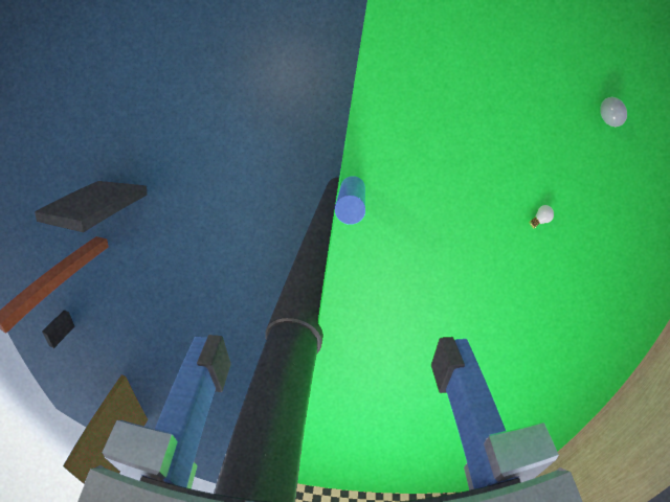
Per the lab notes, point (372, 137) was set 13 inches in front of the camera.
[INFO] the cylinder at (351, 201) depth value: 11 inches
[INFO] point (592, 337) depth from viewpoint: 17 inches
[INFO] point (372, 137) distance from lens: 13 inches
